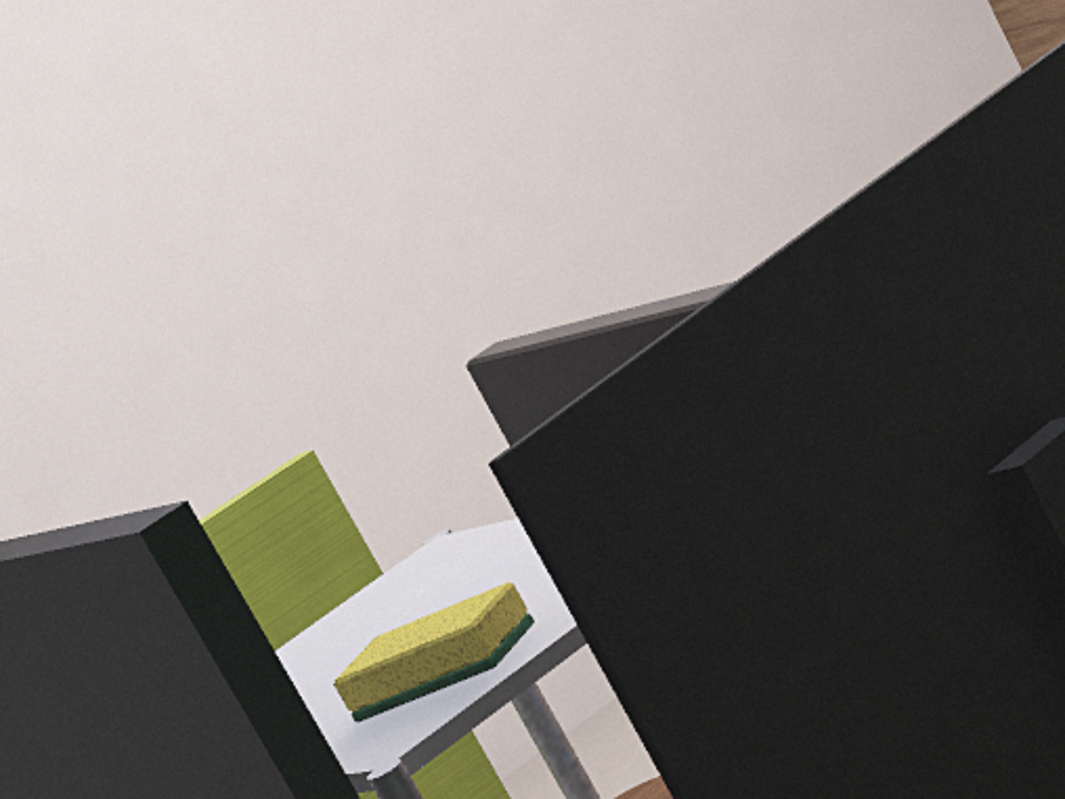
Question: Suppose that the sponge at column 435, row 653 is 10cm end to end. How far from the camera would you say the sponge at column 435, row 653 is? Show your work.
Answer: Real span = 10.0 cm (as stated)
Edge pixels: (337, 692), (527, 614)
Span in pixels = sqrt((527 - 337)^2 + (692 - 614)^2) = 205 px
Focal length: about 4140 px
Distance from the camera = focal length * real span / span in pixels = 4140 * 10.0 / 205 = 202.0 cm
